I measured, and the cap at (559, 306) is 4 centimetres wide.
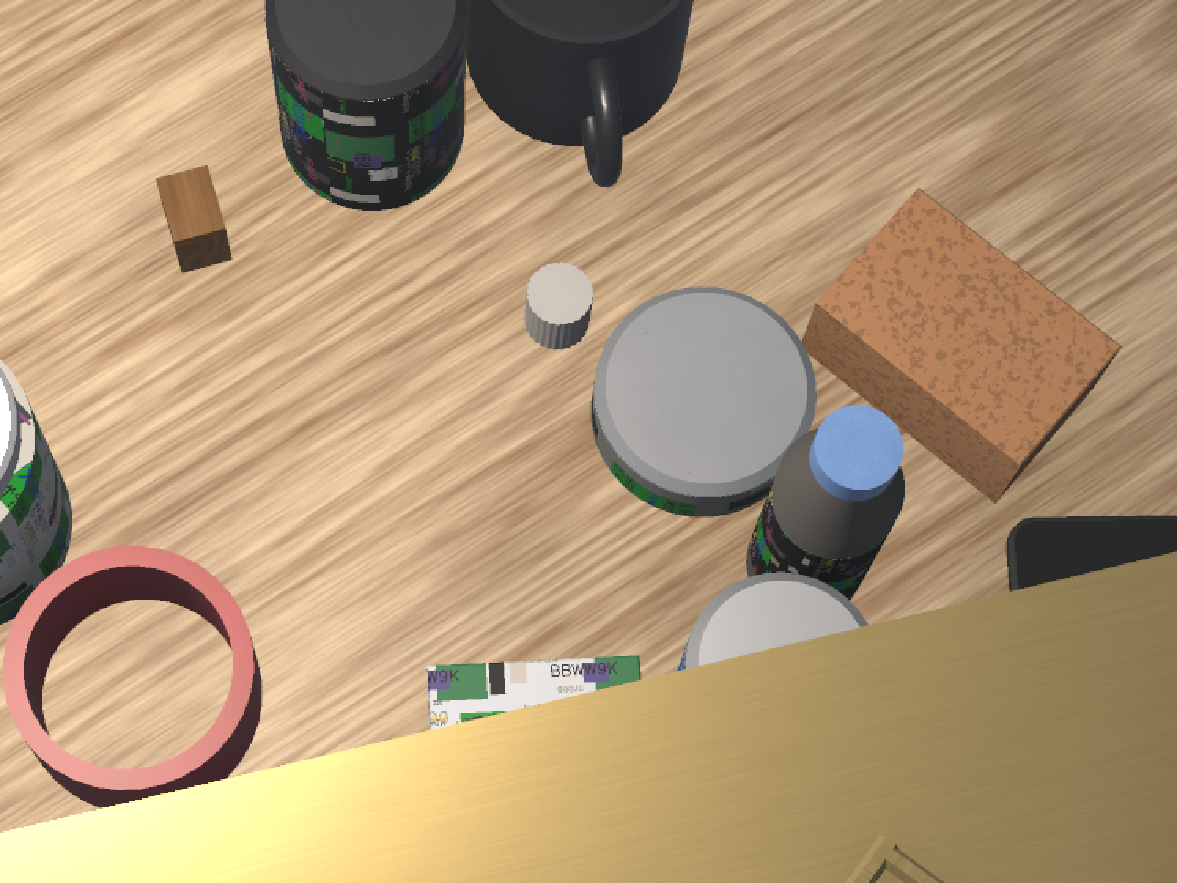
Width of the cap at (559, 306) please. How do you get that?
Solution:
Real span = 4.0 cm, as given
So the width is 4.0 cm.
